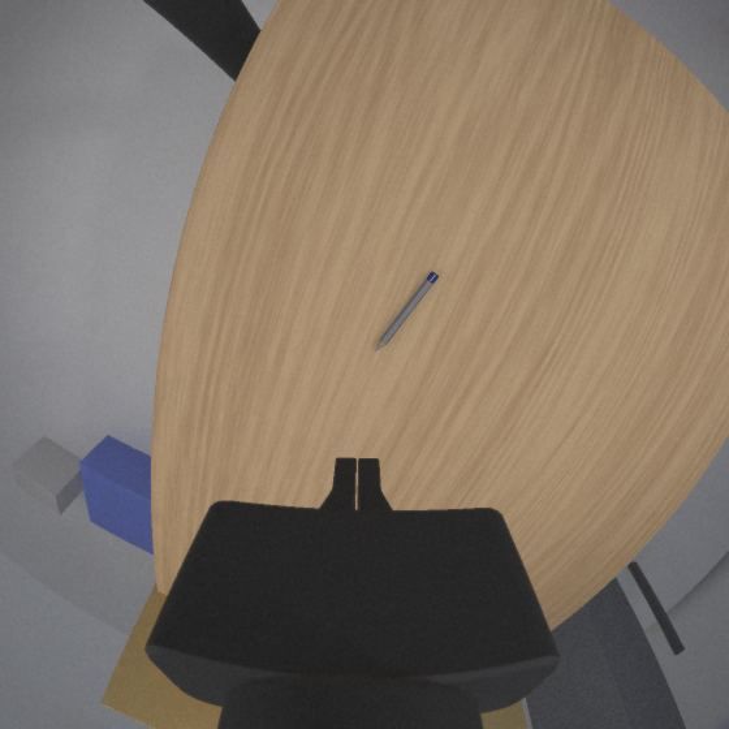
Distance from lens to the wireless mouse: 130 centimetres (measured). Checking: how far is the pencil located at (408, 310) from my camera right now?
Estimated at 31.7 centimetres.

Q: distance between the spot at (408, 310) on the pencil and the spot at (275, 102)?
23.1 centimetres or so.

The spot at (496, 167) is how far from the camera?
Around 27.2 centimetres.

